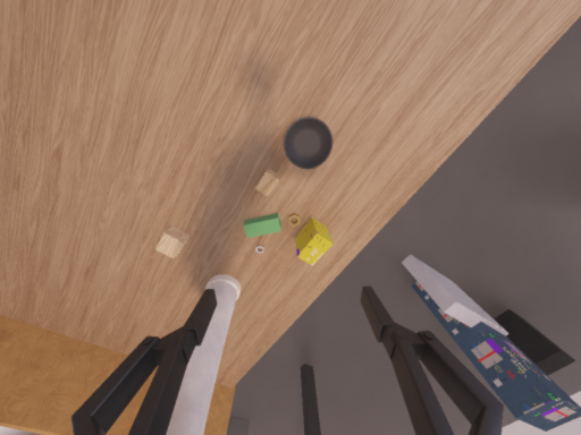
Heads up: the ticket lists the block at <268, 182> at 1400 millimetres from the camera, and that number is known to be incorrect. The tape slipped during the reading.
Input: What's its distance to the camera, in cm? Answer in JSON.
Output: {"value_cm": 40}
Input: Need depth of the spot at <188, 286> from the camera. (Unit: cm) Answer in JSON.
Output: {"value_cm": 54.1}
